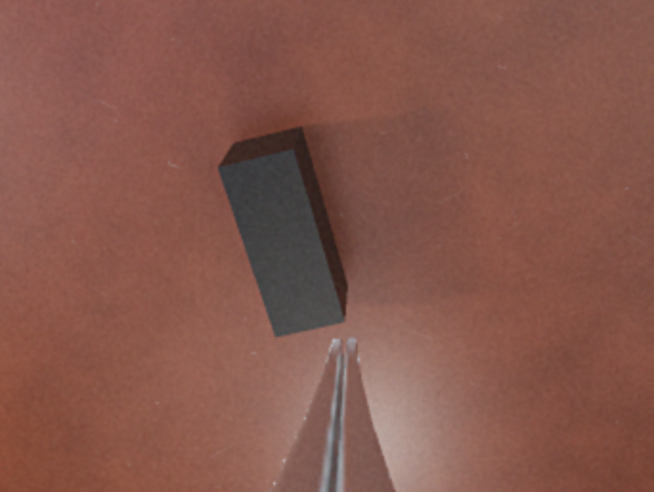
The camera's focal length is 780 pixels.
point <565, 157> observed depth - 0.382 m
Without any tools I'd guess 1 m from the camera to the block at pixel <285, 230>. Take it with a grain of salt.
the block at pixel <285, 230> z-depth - 0.361 m
